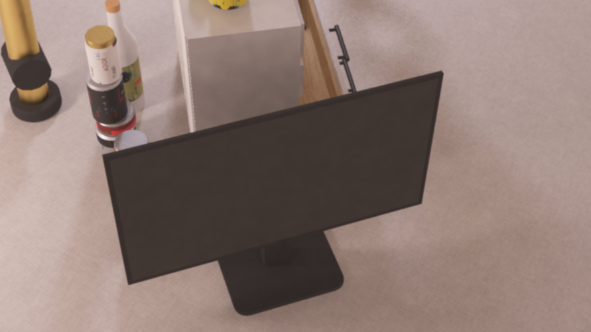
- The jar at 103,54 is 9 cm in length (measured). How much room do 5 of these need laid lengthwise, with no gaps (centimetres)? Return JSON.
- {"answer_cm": 45}
